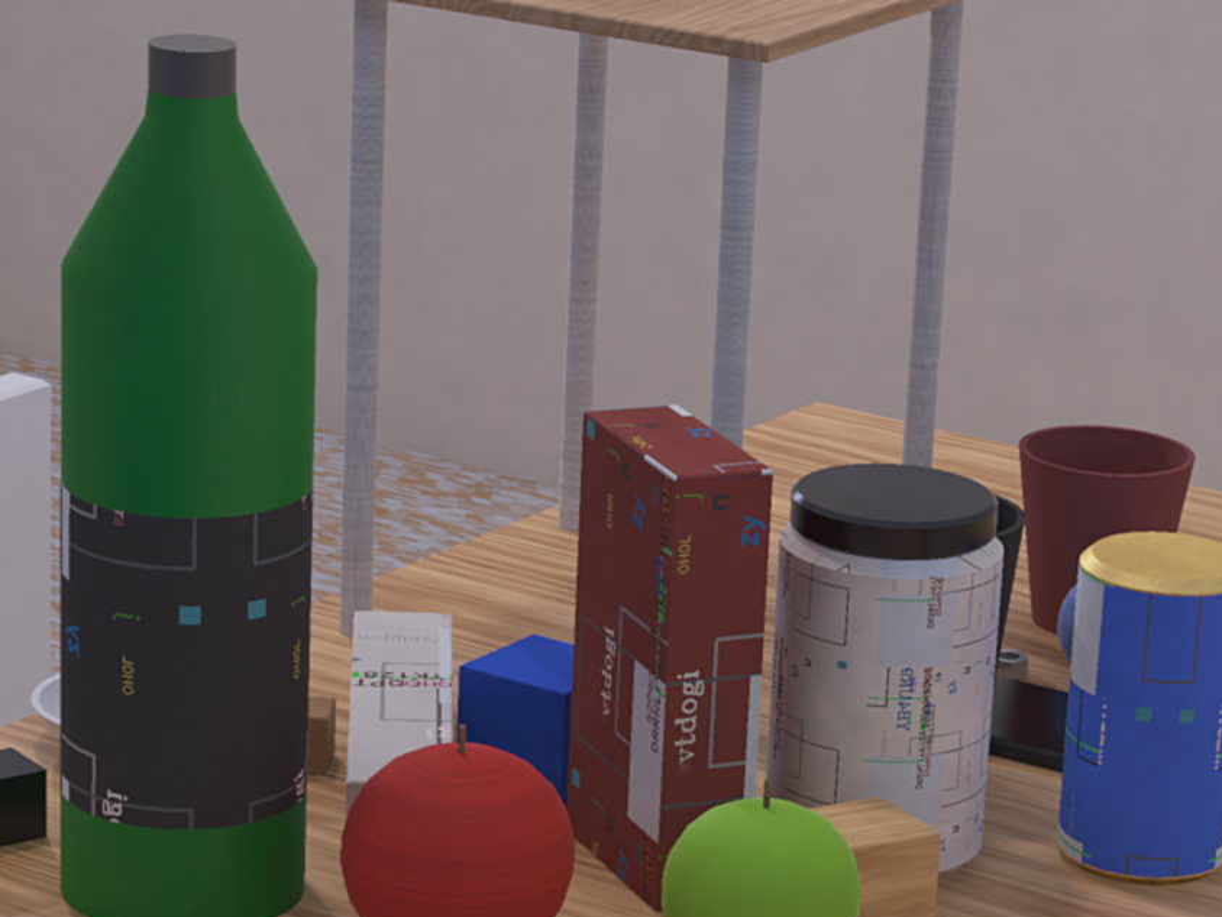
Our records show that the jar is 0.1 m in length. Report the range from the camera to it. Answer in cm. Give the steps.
Actual size: about 10.0 cm (given)
Endpoints: (872, 796), (897, 464)
Apparent size = sqrt((897 - 872)^2 + (796 - 464)^2) = 333 px
Focal length: about 4330 px
Distance from the camera = focal length * actual size / apparent size = 4330 * 10.0 / 333 = 130.0 cm
